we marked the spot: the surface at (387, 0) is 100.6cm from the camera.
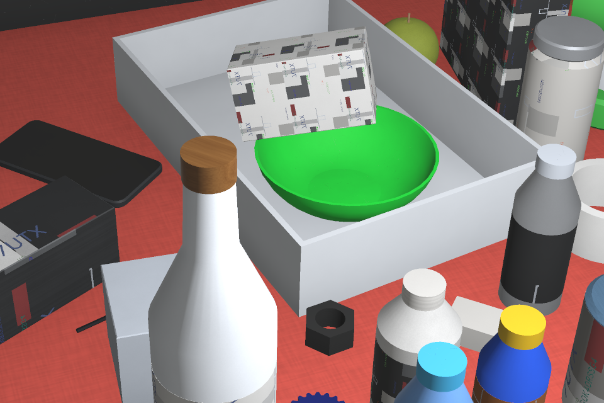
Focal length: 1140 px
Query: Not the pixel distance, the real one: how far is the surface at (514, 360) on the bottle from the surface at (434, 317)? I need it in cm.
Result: 4.6 centimeters
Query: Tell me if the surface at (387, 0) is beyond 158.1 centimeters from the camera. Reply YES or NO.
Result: NO
